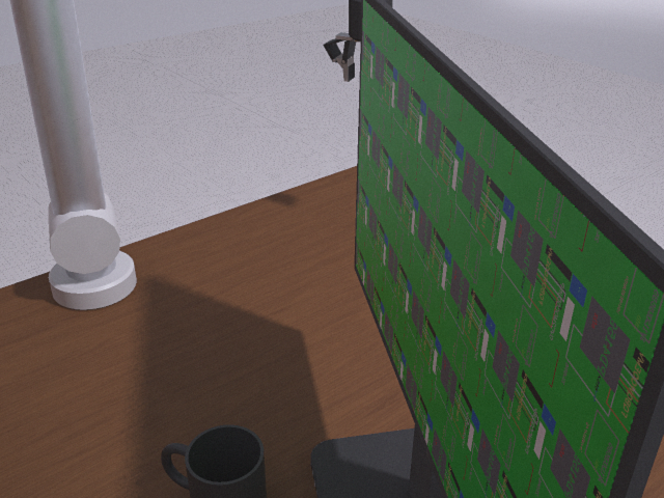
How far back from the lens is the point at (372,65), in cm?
roughly 65.6 cm

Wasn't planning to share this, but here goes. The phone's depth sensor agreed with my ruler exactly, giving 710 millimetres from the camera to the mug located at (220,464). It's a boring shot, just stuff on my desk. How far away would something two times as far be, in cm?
142 cm

